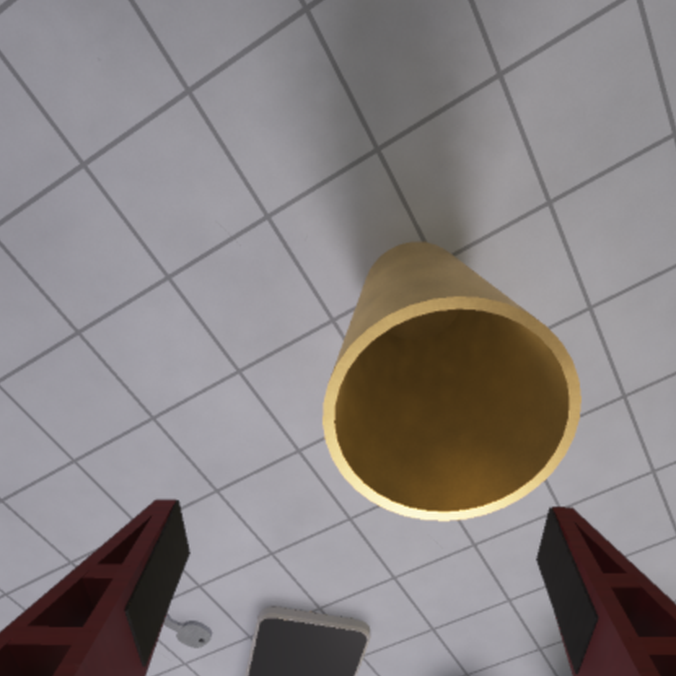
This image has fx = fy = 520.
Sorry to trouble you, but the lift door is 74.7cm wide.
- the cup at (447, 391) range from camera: 19.7cm
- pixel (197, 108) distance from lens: 21.3cm
